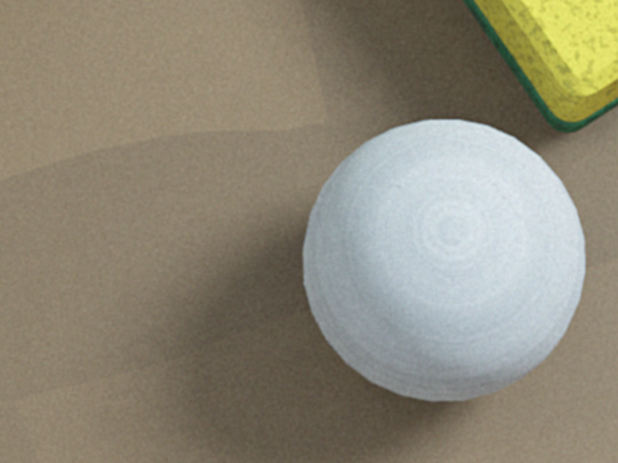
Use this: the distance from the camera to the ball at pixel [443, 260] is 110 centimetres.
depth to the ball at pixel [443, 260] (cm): 110
